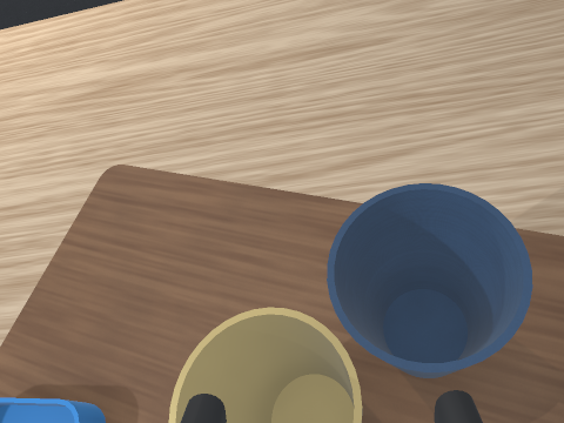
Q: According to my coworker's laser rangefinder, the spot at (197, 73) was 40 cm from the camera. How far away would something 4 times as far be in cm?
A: 160 cm
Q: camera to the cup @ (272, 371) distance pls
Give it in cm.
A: About 22.5 cm
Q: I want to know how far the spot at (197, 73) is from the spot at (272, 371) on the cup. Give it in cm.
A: About 28.1 cm
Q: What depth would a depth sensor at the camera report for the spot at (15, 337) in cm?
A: About 31.7 cm
